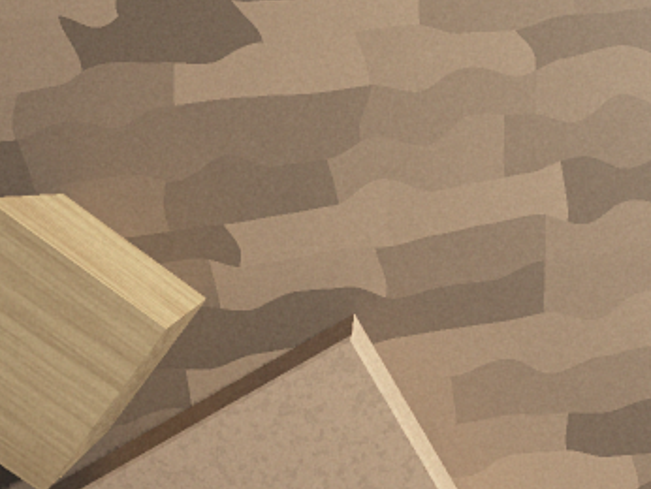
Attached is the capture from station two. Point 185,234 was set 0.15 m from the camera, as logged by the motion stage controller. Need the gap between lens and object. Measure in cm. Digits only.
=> 15
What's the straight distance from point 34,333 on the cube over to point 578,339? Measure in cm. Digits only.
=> 8.9
